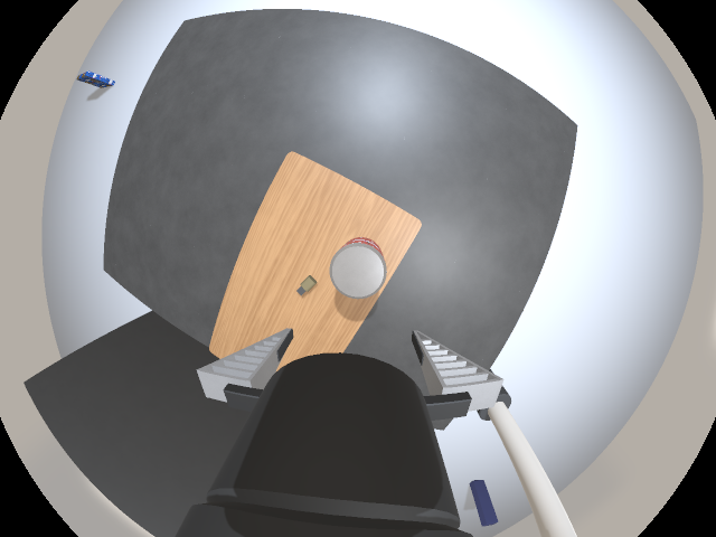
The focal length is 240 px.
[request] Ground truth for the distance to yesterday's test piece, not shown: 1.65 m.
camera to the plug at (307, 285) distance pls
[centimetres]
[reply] About 41.2 cm.
